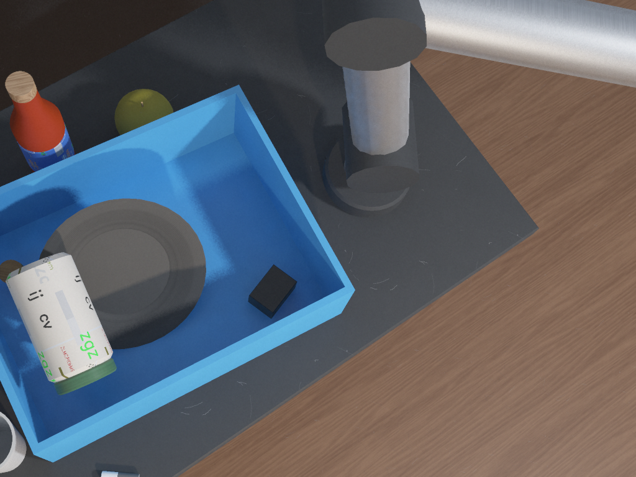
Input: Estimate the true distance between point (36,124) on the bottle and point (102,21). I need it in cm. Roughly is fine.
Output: 59
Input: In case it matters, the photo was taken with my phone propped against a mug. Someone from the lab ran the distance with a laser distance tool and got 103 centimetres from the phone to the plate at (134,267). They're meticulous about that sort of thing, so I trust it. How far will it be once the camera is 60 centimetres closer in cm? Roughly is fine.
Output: 43
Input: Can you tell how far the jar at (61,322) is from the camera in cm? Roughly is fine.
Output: 91
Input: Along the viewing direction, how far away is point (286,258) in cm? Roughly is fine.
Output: 112
